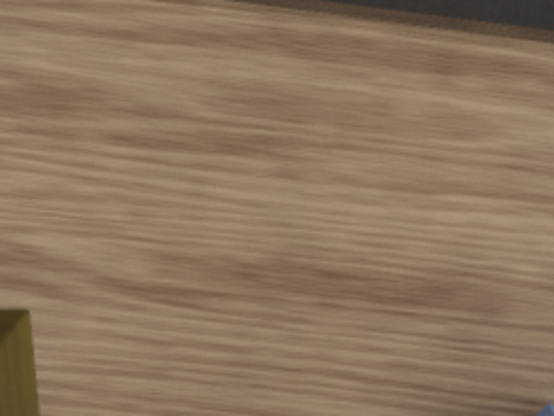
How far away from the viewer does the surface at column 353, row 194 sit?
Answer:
~24.6 cm
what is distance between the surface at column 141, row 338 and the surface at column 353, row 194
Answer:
~6.6 cm
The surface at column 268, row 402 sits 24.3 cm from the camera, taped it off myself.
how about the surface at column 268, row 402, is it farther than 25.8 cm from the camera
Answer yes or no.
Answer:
no
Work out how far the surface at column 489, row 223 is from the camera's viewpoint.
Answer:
~22.4 cm
